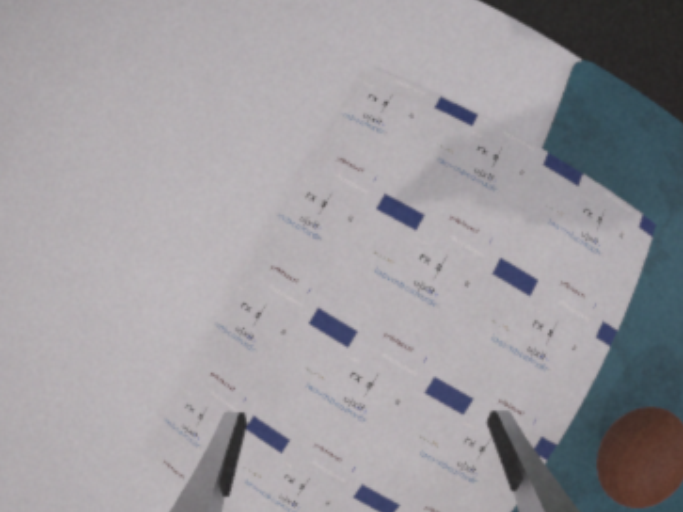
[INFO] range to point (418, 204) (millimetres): 219
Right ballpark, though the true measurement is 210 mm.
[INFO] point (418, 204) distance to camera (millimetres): 210
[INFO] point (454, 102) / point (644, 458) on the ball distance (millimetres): 218
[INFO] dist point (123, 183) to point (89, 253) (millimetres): 56
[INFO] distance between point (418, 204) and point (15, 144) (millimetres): 368
